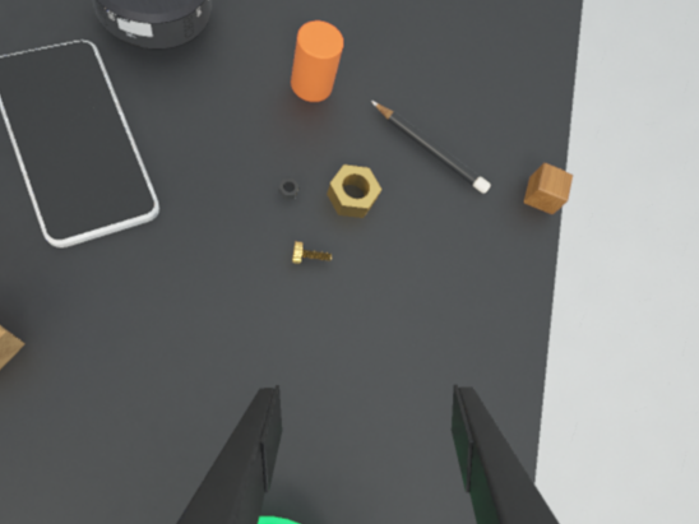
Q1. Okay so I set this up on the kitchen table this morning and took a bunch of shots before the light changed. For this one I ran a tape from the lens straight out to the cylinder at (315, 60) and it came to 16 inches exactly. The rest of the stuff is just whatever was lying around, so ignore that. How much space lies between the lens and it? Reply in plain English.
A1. Depth: 16 inches.

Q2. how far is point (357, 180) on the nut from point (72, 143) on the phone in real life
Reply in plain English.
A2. It comes to 7.8 inches.

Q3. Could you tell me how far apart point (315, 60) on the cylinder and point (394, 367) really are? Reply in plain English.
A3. It comes to 8.7 inches.

